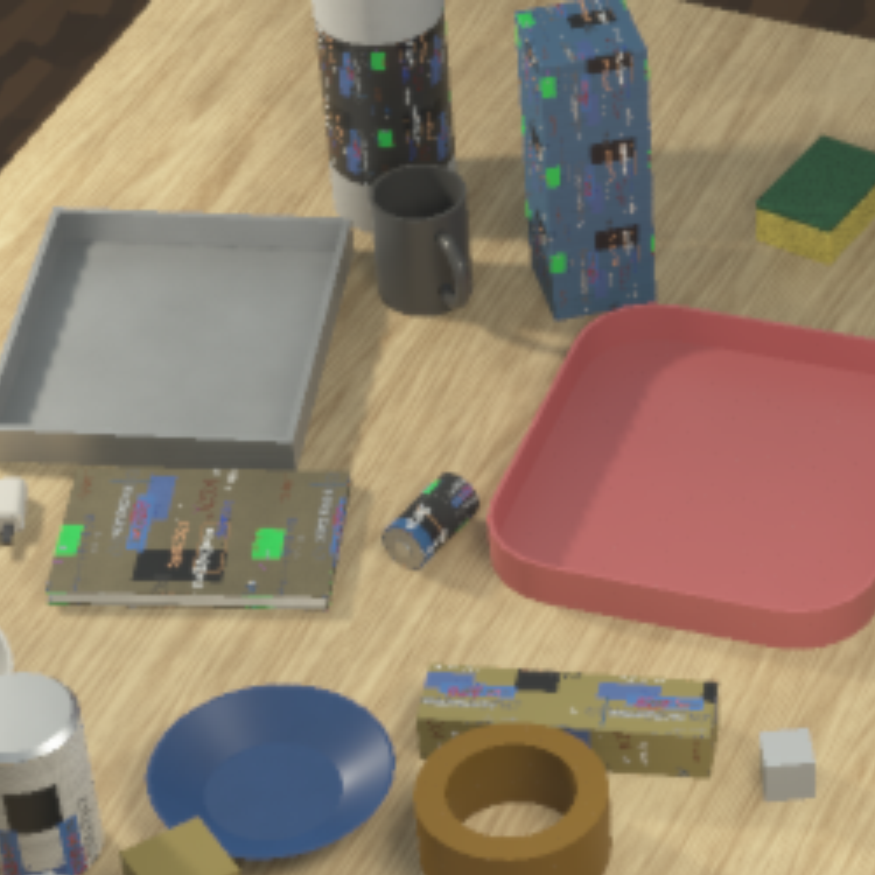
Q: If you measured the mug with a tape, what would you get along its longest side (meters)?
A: 0.1 m
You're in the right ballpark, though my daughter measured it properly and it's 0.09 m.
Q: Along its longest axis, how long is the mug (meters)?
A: 0.09 m
